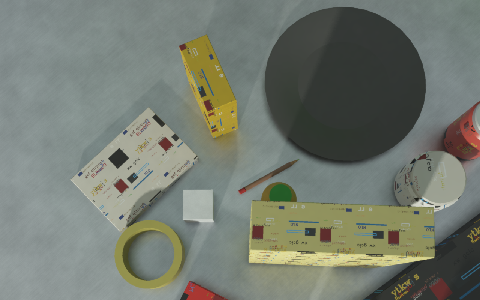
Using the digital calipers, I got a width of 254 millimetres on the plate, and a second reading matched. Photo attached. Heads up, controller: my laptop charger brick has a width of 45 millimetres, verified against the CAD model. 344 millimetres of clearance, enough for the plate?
yes
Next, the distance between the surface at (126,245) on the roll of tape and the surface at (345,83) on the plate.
427 millimetres
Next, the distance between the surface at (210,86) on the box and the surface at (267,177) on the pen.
201 millimetres
